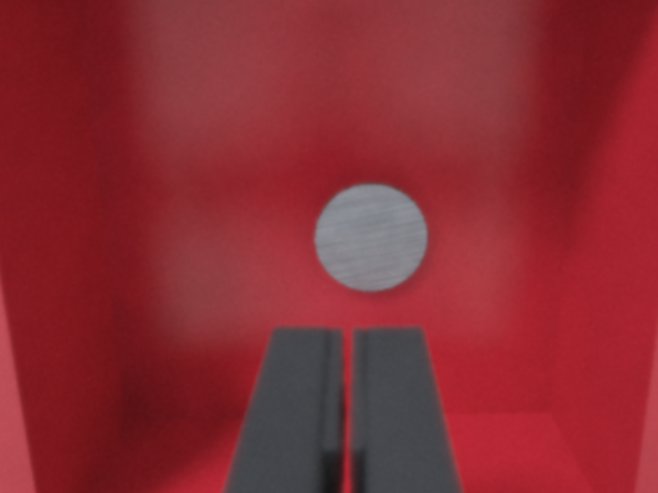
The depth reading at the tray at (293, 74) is 12 cm.
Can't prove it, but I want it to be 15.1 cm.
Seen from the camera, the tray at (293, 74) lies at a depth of 12 cm.
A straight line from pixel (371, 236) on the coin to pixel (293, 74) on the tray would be 3.5 cm long.
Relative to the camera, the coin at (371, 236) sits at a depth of 12.8 cm.
